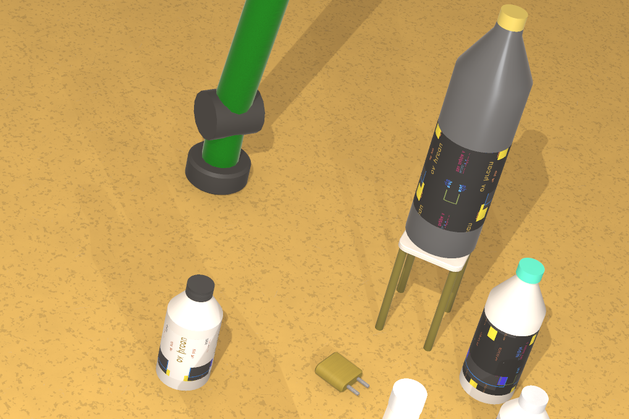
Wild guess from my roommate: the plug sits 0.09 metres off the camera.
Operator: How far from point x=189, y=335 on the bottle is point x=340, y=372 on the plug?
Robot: Estimated: 0.2 metres.
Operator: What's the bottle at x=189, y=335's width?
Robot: It measures about 0.06 metres.
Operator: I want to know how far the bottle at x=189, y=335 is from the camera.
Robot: 1.43 metres, roughly.
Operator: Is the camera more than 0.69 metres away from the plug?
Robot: yep
